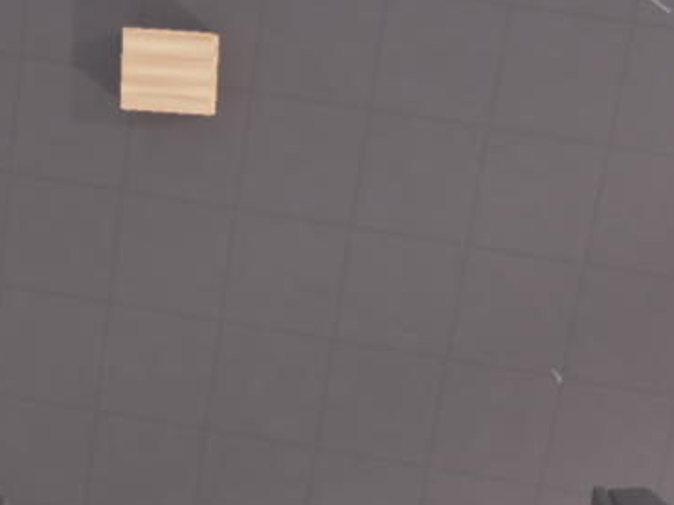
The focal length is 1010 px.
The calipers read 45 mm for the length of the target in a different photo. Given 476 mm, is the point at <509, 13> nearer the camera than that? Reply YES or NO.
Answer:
YES
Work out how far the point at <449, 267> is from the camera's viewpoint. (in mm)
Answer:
393 mm
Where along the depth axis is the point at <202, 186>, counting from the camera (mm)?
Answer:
394 mm
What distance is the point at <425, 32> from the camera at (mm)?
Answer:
381 mm
